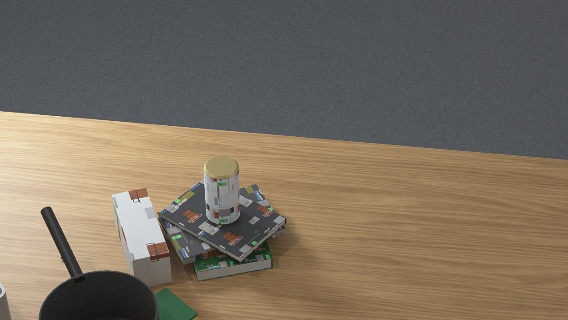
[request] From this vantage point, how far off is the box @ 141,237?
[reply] 6.9 ft.
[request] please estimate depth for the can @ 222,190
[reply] About 6.9 ft.
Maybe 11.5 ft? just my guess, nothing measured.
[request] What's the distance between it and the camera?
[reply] Looks like 6.9 ft.
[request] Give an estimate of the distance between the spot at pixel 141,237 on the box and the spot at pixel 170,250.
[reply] Close to 0.3 ft.
